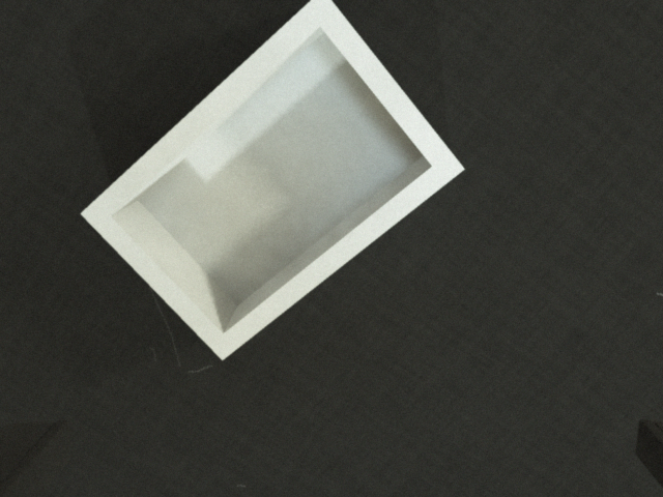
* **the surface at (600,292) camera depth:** 21.6 cm
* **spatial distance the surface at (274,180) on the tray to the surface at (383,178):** 3.8 cm
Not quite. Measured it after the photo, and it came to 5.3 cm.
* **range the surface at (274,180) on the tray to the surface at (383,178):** 5.3 cm
